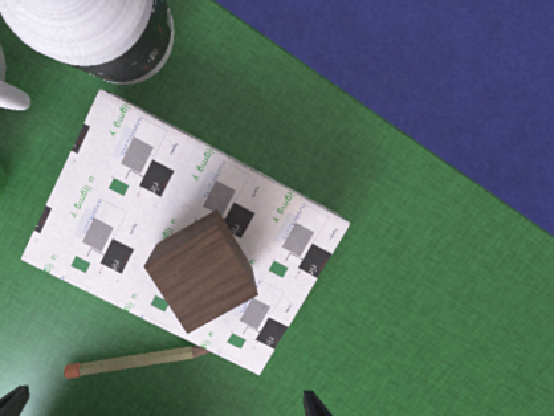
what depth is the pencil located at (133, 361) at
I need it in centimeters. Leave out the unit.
29.7
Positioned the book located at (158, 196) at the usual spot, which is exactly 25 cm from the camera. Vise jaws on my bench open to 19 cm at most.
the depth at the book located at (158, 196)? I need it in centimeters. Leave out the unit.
25
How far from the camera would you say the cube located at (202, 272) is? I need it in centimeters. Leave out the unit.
21.6
